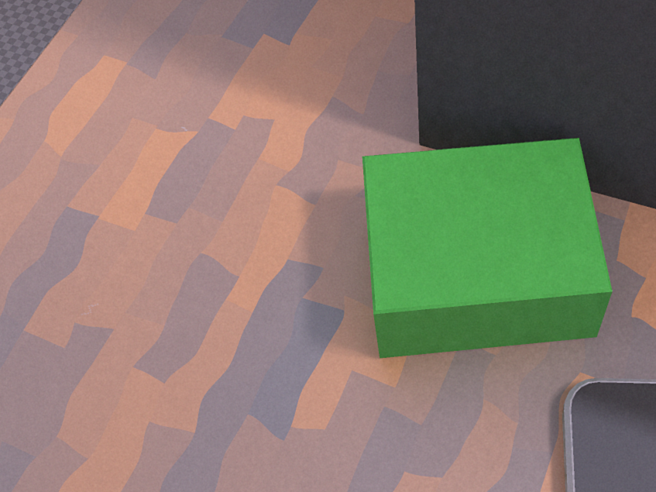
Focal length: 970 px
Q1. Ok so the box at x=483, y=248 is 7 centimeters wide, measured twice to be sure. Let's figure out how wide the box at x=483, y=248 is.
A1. The answer is 7 centimeters.

